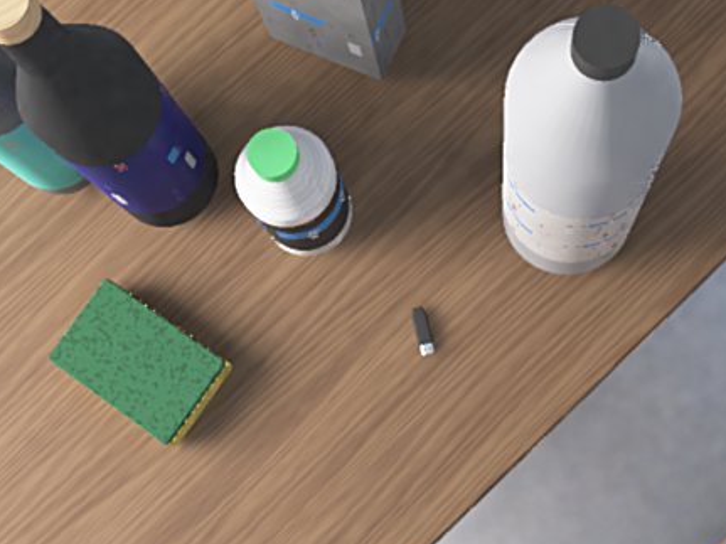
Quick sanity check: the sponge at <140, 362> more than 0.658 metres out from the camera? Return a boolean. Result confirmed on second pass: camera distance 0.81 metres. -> True
